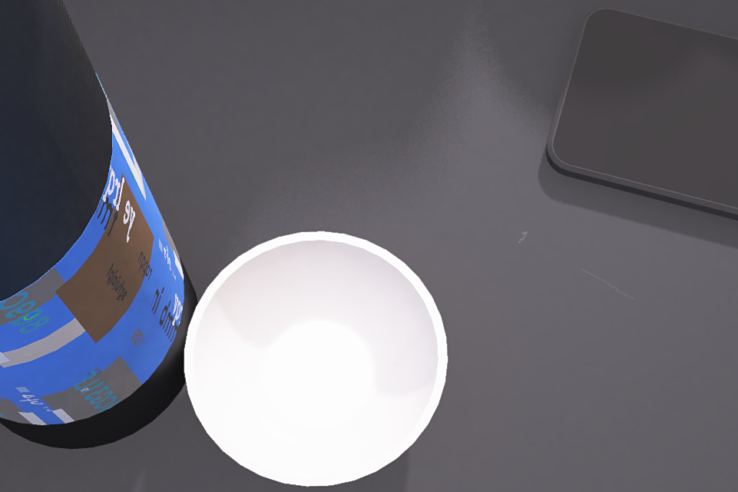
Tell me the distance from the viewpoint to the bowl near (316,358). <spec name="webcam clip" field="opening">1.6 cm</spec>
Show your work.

Physical size ≈ 8.9 cm
Opposite edges: (186, 343), (444, 374)
Size in pixels = √((444 − 186)² + (374 − 343)²) = 260 px
Focal length ≈ 1260 px
Distance = focal length × physical size / size in pixels = 1260 × 8.9 / 260 = 43.1 cm
